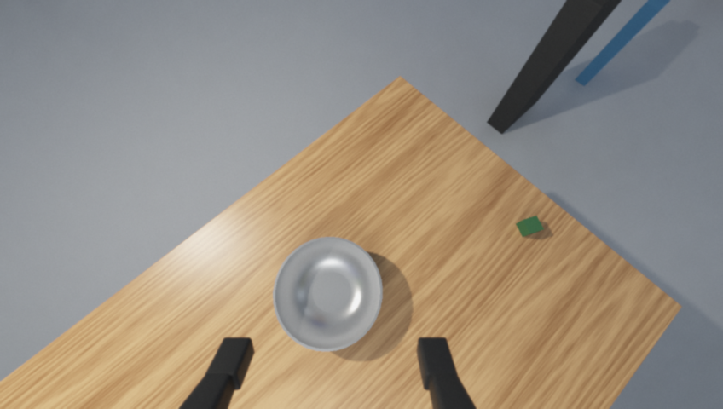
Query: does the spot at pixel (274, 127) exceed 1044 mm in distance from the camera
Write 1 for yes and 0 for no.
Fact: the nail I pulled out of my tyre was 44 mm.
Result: 1
